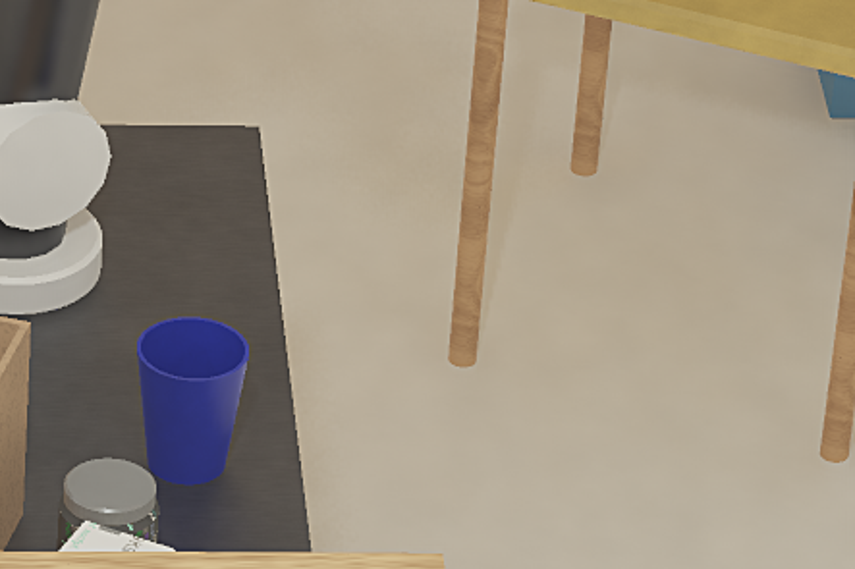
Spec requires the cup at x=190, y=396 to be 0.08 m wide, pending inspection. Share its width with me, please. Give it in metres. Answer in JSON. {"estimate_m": 0.07}
